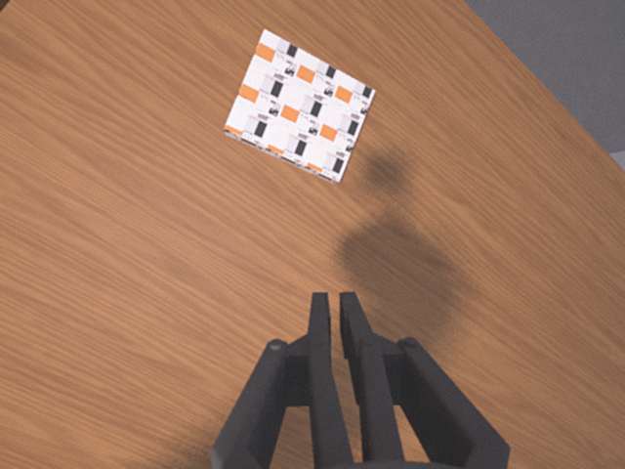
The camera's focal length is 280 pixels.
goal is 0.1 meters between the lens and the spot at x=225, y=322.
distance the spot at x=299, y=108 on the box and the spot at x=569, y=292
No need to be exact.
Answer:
0.57 meters.
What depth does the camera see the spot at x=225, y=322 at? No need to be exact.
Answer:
0.38 meters.
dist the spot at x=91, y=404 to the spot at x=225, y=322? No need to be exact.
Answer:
0.19 meters.
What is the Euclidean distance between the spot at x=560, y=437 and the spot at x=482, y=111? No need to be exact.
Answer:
0.61 meters.
